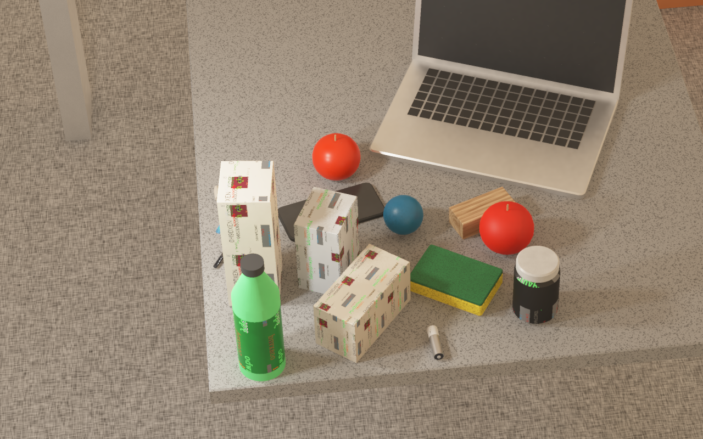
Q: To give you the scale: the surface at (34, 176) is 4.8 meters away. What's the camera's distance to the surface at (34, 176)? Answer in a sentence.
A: The surface at (34, 176) is at a depth of 4.8 meters.
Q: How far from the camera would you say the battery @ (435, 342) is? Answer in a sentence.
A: The camera sees the battery @ (435, 342) at a depth of 2.98 meters.
